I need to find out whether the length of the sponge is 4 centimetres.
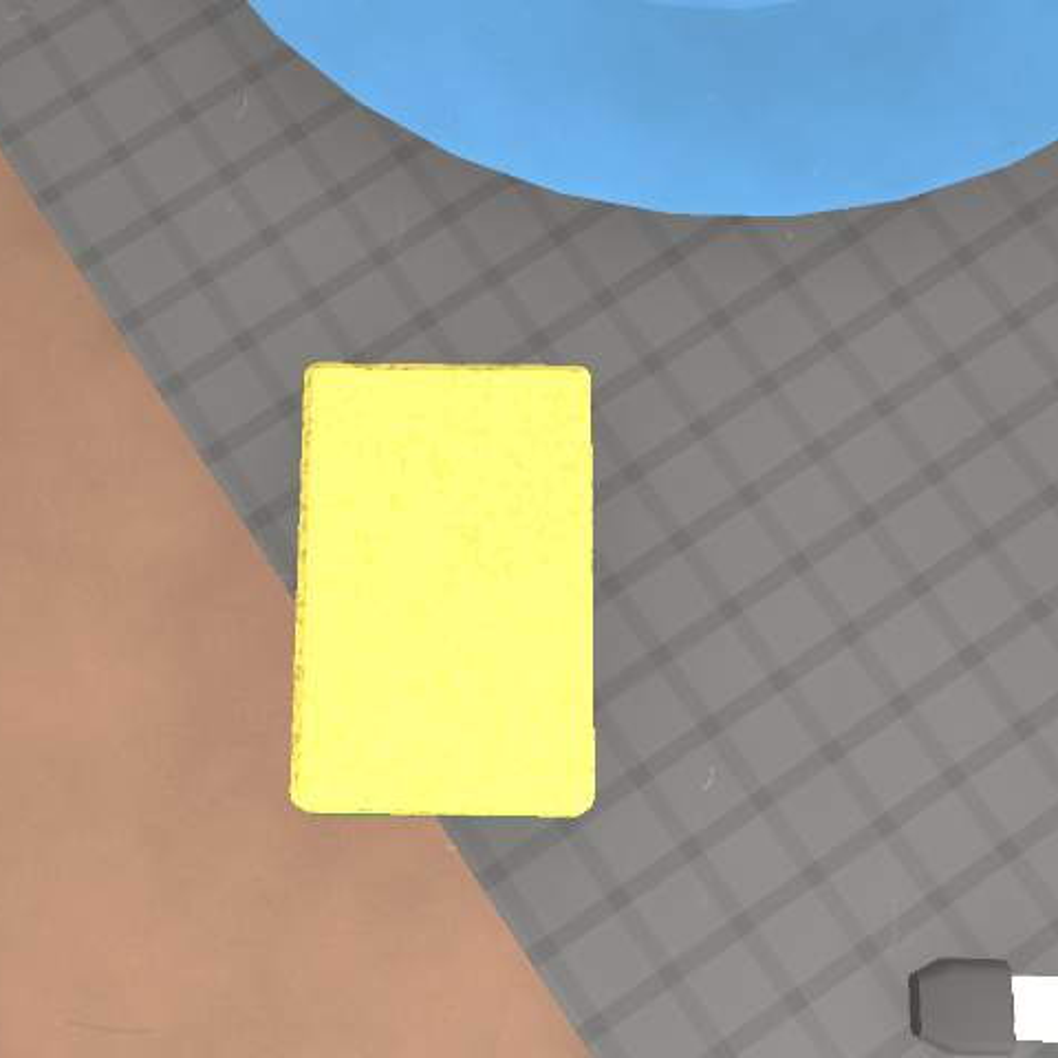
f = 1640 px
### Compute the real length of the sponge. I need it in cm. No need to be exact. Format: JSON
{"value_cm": 9}

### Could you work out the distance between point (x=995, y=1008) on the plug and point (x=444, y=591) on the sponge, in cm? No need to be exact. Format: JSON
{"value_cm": 13}

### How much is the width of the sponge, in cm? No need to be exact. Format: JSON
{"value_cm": 6}

